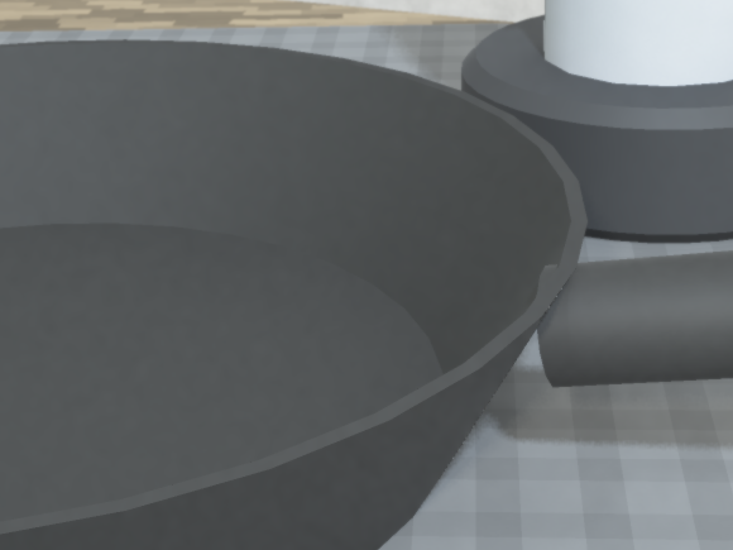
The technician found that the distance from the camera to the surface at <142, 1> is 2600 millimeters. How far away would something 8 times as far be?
20800 millimeters
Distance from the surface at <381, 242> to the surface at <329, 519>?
about 101 millimeters
